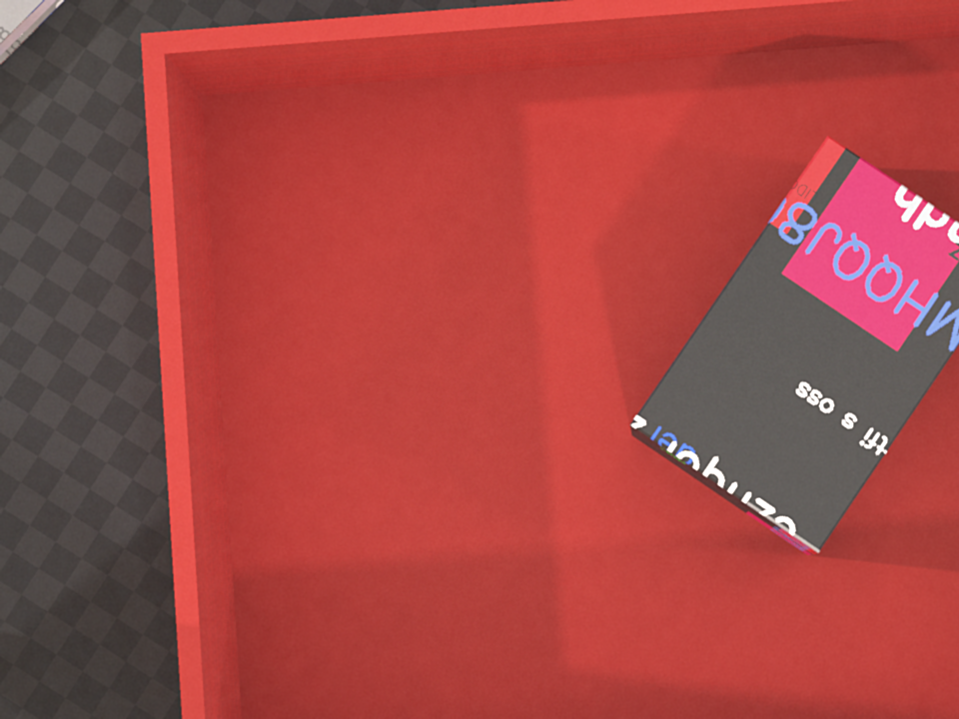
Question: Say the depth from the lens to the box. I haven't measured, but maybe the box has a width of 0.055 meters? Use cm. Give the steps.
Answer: True size ~ 7.5 cm
Edges: (727, 284), (914, 410)
Size in pixels = sqrt((914 - 727)**2 + (410 - 284)**2) = 225 px
Focal length ~ 2520 px
Depth = focal length * true size / size in pixels = 2520 * 7.5 / 225 = 84.0 cm
